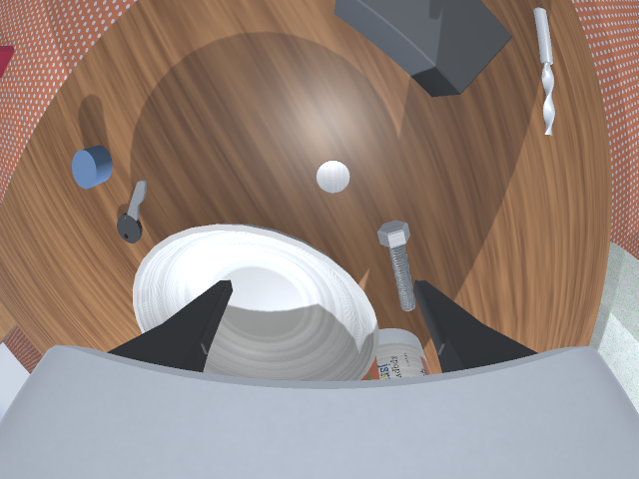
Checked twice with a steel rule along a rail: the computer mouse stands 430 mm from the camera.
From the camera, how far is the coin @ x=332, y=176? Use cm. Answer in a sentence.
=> The camera depth at the coin @ x=332, y=176 is 14.5 centimeters.
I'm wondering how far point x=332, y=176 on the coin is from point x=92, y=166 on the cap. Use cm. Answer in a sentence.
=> The distance from point x=92, y=166 on the cap to point x=332, y=176 on the coin is 14.8 centimeters.
